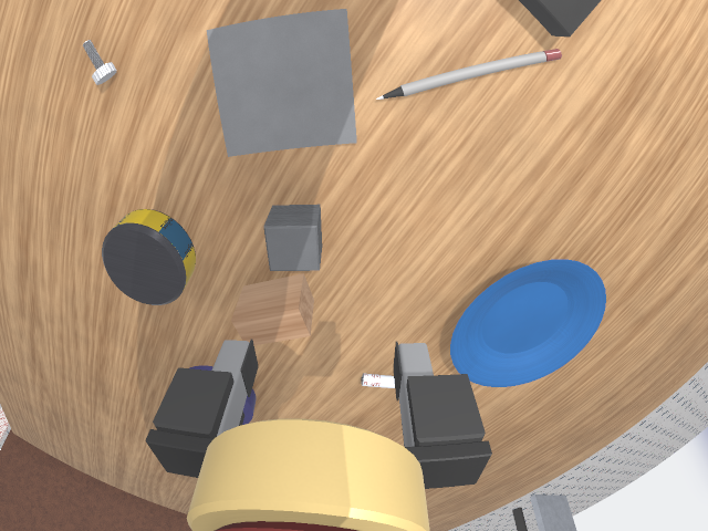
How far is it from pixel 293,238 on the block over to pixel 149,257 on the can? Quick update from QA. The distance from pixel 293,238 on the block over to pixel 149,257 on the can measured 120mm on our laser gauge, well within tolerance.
120mm
